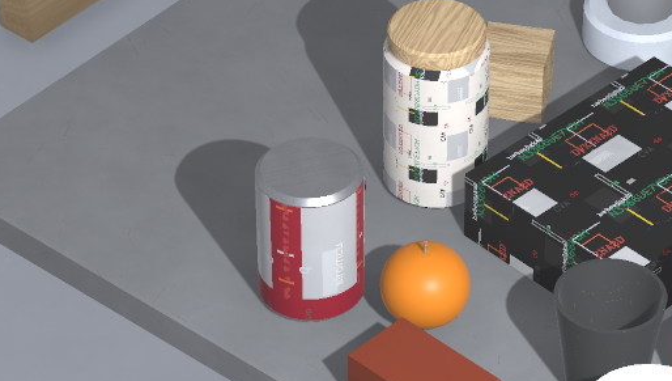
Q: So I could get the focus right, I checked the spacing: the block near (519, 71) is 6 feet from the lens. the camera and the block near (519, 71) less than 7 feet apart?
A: Yes.
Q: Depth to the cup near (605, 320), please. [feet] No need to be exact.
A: 5 feet.
